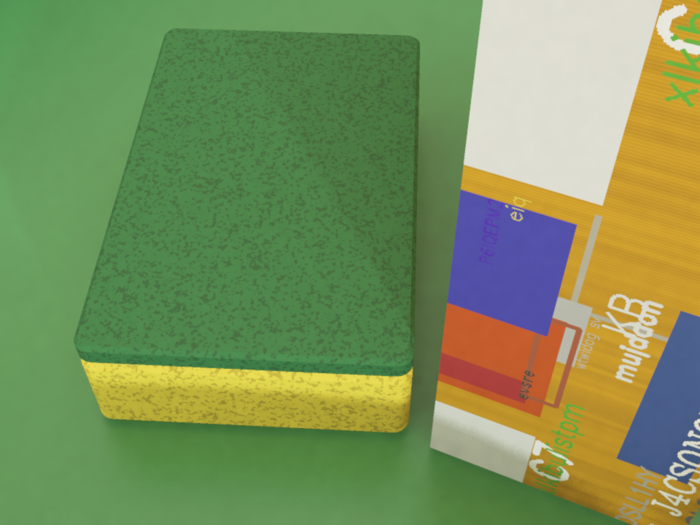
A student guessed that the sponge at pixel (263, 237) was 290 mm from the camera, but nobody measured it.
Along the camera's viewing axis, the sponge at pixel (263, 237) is 222 mm out.
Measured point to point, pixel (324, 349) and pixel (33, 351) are 83 mm apart.
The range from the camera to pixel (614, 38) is 122 mm.
